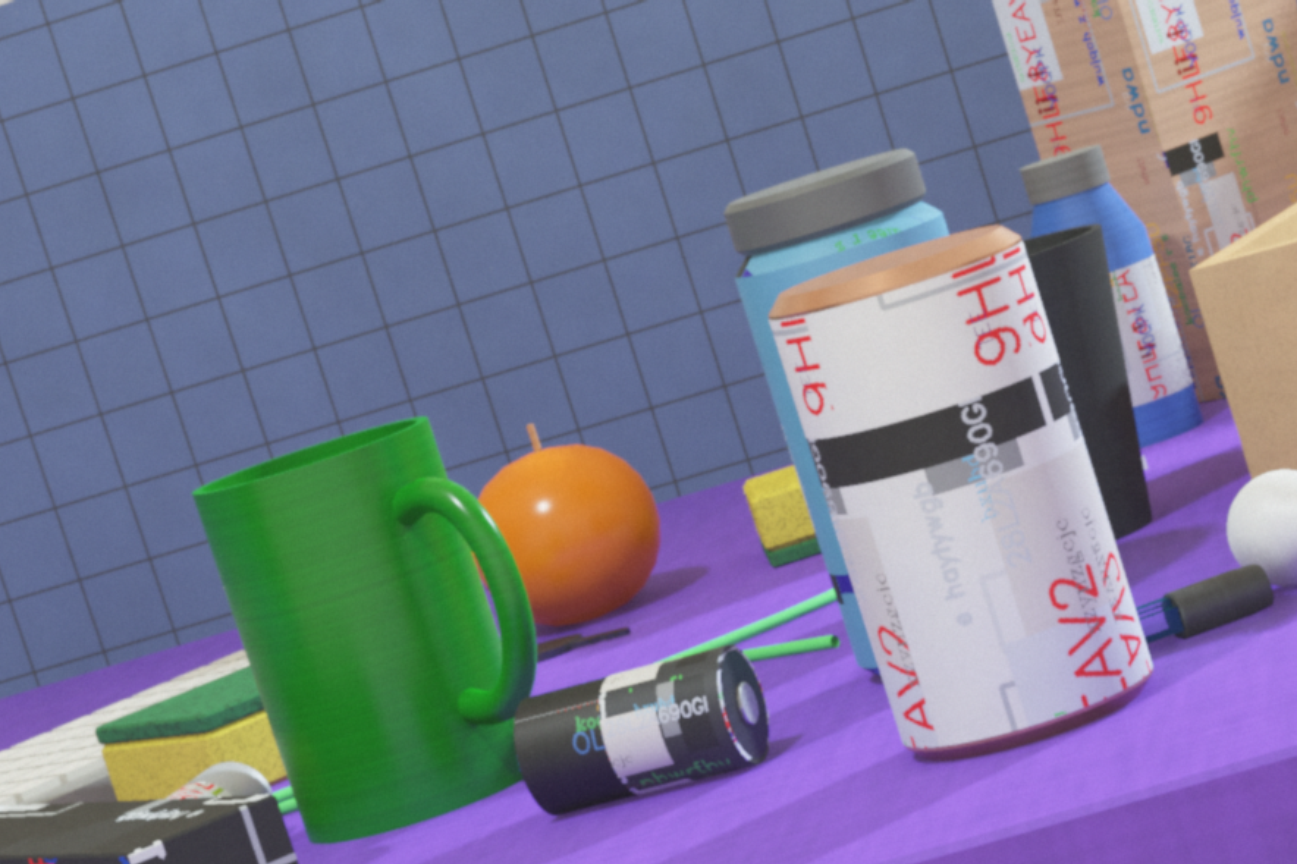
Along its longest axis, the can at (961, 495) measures 12.5 centimetres.
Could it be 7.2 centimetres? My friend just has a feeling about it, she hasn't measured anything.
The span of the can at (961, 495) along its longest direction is 12.5 centimetres.
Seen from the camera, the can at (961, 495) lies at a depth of 108.6 centimetres.
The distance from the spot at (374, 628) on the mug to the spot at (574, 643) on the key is 26.5 centimetres.
